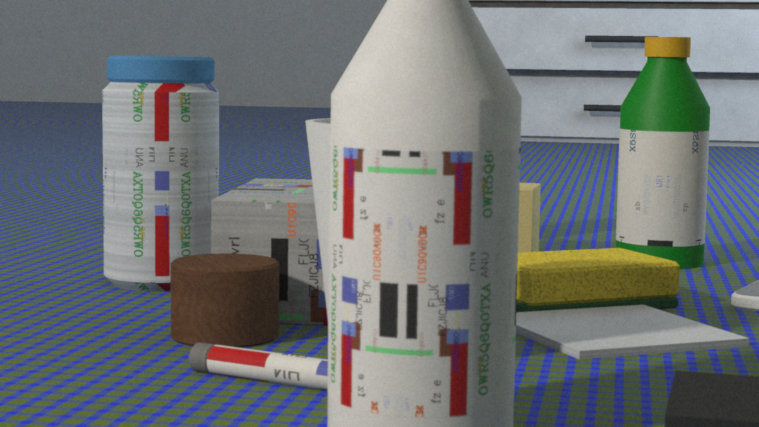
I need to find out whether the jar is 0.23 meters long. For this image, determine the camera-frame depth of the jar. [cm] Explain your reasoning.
Real size: about 13.3 cm
Edges: (160, 56), (160, 291)
Apparent size = 291 - 56 = 235 px
Focal length: about 1340 px
Depth = focal length * real size / apparent size = 1340 * 13.3 / 235 = 75.8 cm
